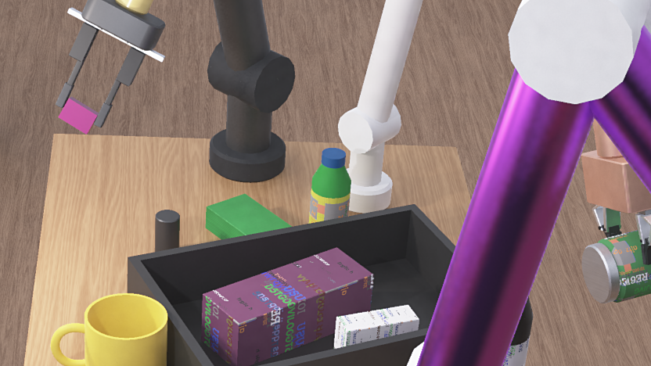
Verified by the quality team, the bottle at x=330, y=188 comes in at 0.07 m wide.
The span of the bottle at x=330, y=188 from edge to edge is 0.07 m.
